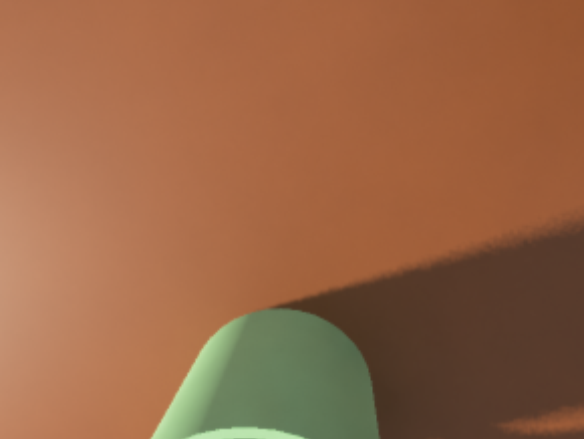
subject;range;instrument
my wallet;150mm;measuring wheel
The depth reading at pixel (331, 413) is 142mm.
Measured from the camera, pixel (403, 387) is 209mm away.
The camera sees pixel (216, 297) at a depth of 208mm.
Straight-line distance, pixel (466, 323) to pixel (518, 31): 105mm.
